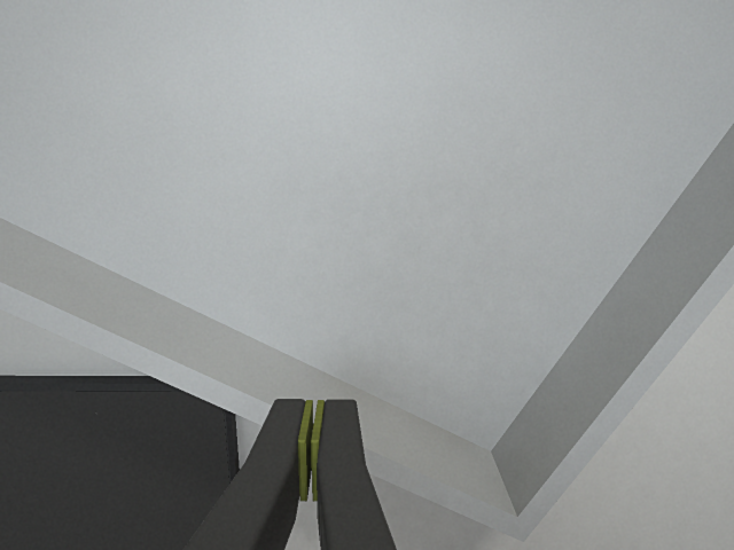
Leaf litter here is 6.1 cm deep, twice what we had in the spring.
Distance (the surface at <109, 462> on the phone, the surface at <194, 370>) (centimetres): 6.9
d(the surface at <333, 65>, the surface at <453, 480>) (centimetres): 12.6
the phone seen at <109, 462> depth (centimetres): 16.8
